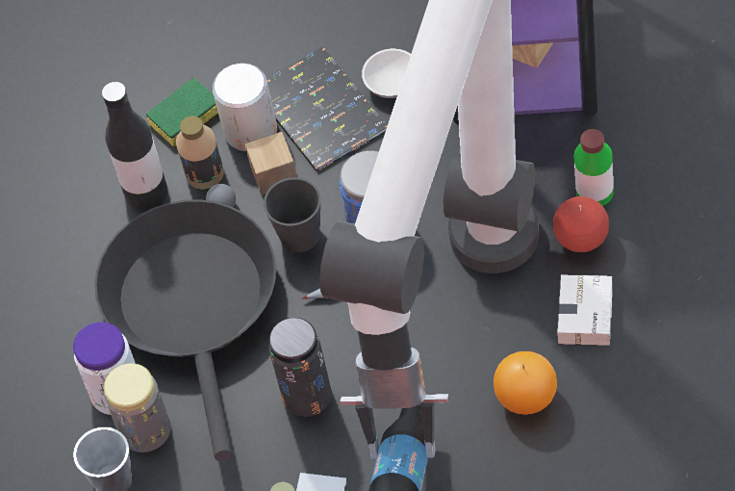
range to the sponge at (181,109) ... 3.4 m
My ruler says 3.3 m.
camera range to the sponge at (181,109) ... 3.3 m
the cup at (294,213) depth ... 3.2 m
